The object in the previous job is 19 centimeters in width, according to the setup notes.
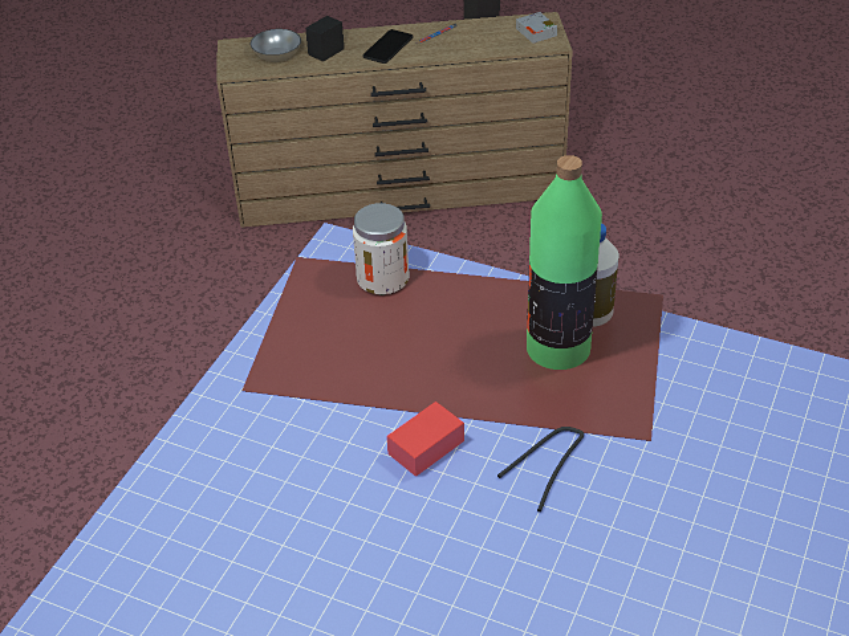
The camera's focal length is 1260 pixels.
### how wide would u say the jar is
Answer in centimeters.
Around 7 centimeters, I'd say.

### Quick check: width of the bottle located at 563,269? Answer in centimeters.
9 centimeters

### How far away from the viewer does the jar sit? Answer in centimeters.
Around 176 centimeters.

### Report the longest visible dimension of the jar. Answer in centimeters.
I'd put the jar at 13 centimeters.

